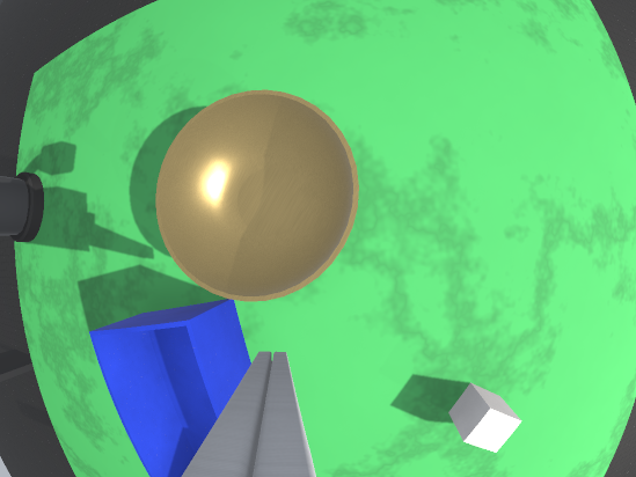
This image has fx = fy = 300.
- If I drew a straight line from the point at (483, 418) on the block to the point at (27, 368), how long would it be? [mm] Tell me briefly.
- Somewhere around 2275 mm.
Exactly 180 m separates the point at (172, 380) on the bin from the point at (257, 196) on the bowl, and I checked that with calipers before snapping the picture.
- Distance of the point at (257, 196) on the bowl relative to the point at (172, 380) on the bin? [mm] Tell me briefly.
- That 180 m doesn't fit this picture. I'd estimate 183 mm.
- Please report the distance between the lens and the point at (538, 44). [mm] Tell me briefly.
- Estimated at 192 mm.
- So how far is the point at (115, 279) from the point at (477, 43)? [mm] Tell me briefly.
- Around 398 mm, point to point.
